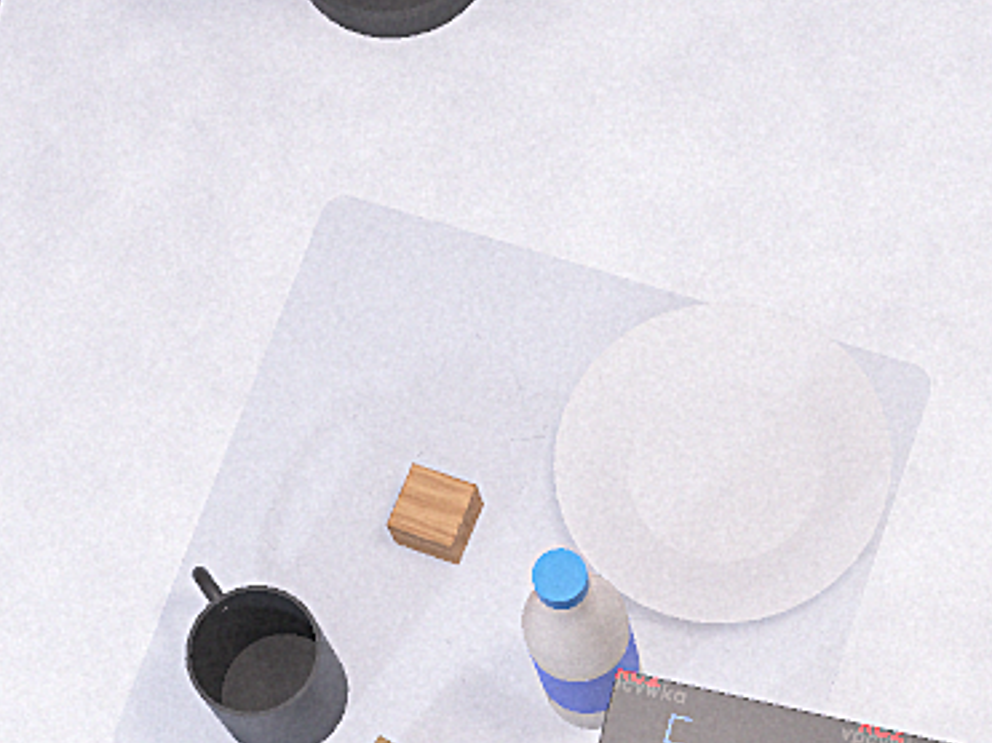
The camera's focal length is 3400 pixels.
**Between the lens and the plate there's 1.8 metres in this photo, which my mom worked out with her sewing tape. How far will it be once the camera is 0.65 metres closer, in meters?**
That would be 1.15 metres.

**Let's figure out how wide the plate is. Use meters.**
0.18 metres wide.

